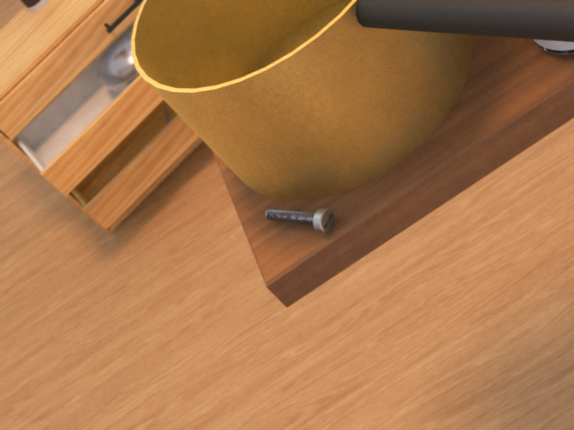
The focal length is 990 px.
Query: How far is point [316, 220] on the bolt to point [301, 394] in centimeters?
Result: I get 123.1 cm.
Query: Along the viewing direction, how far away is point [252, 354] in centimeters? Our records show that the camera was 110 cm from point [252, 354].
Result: The depth is 110 cm.
